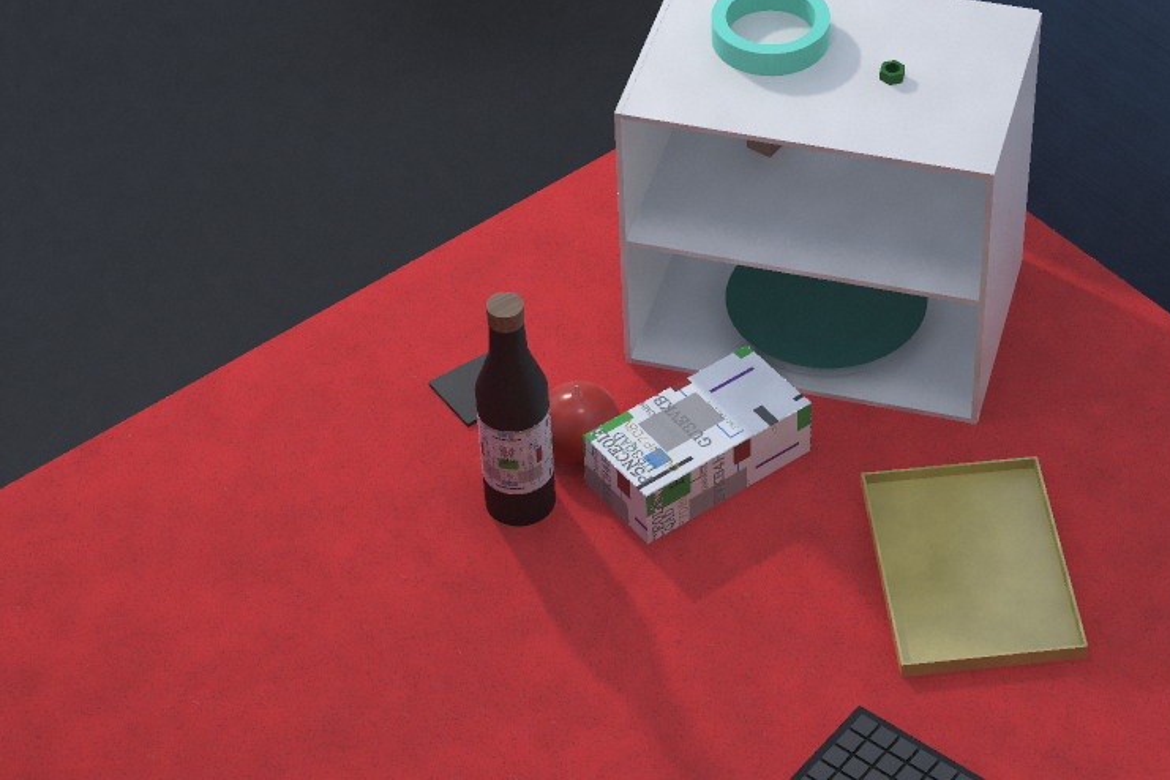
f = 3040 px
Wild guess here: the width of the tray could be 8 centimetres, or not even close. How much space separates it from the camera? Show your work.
True size: about 15.3 cm
Edge pixels: (883, 584), (1059, 547)
Apparent size = sqrt((1059 - 883)^2 + (584 - 547)^2) = 180 px
Depth = focal length * true size / apparent size = 3040 * 15.3 / 180 = 258.4 cm
